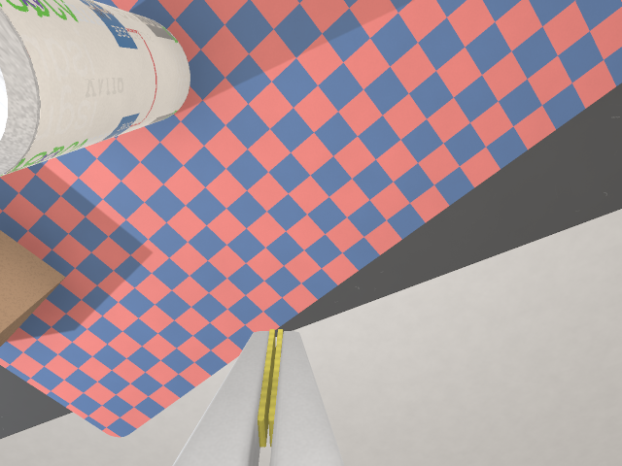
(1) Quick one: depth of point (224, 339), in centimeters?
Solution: 28.1 centimetres
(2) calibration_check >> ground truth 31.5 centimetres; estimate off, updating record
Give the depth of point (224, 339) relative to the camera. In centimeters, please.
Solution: 31.5 centimetres
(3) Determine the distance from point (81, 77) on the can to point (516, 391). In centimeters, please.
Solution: 184.5 centimetres
